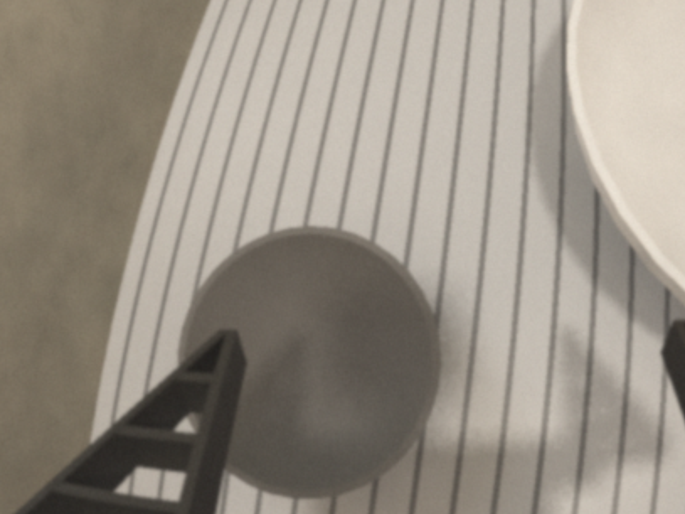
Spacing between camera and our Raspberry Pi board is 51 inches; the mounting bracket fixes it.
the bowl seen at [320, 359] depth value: 9 inches
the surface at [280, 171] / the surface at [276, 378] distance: 4 inches
